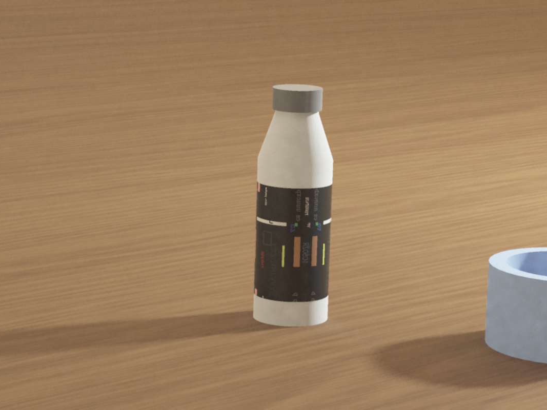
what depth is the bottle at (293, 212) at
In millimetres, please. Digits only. 1166
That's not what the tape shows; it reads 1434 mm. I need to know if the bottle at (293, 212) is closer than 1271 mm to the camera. No.
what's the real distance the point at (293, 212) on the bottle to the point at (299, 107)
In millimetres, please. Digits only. 76
